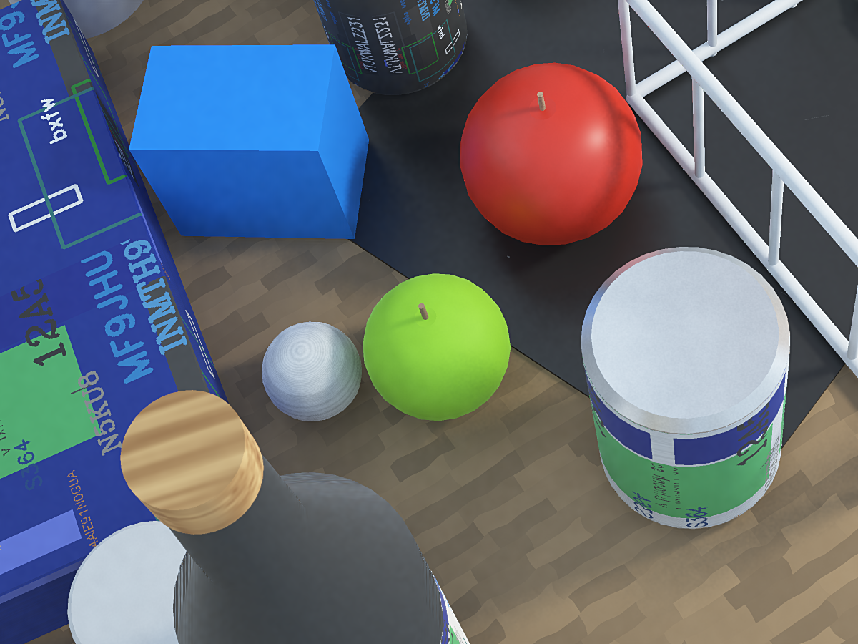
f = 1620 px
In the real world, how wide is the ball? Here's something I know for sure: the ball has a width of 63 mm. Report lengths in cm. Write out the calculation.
True size = 6.3 cm, as given
No estimate is needed, so the answer is 6.3 cm.
